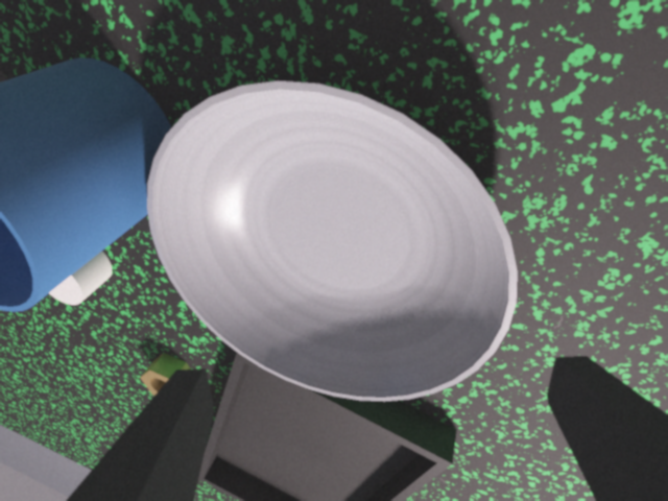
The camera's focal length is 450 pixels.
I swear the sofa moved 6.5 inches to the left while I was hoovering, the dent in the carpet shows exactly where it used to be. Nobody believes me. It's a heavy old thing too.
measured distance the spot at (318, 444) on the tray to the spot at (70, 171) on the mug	11.9 inches
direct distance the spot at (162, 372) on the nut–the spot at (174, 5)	11.3 inches
